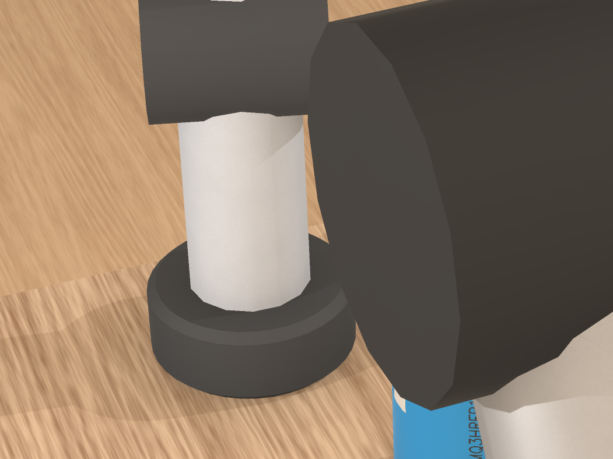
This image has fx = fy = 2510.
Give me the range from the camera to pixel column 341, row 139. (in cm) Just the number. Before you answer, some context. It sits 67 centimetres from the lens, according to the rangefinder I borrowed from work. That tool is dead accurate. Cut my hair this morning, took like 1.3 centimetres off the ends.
67
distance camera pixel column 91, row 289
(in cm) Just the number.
114
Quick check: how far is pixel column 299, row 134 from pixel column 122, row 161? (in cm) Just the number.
149.3
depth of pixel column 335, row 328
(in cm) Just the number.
106.5
